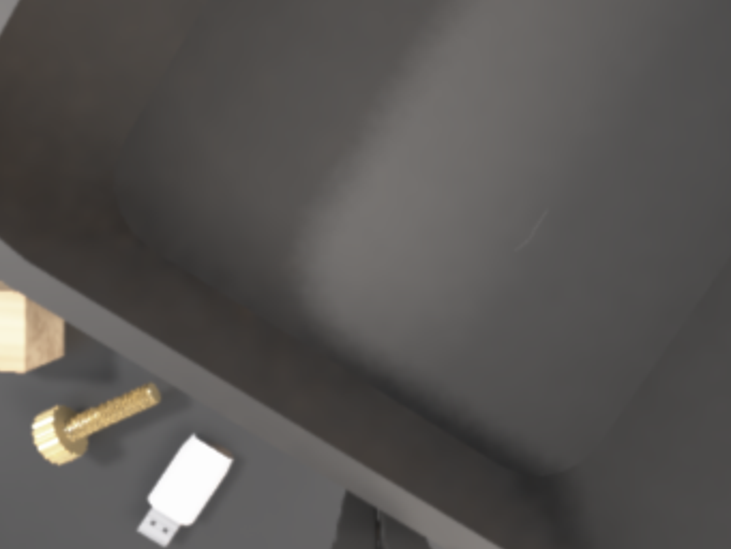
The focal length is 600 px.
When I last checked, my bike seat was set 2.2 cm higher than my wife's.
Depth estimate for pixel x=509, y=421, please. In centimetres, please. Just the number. 21.9
